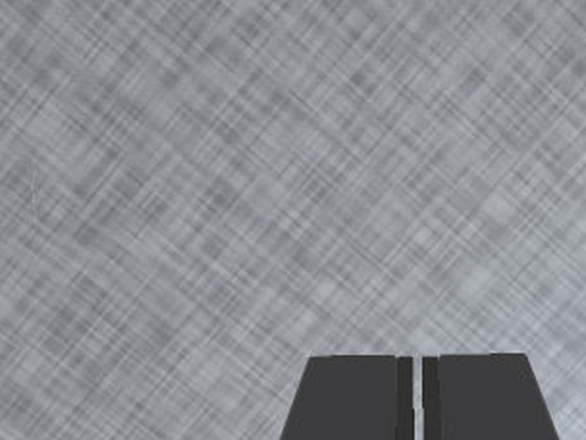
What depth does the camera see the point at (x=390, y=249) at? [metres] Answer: 0.287 m
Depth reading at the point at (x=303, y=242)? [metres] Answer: 0.288 m
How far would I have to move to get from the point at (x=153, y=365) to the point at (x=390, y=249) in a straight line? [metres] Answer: 0.082 m
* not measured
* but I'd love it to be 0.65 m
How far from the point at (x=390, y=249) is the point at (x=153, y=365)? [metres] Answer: 0.082 m
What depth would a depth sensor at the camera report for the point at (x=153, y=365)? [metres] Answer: 0.298 m
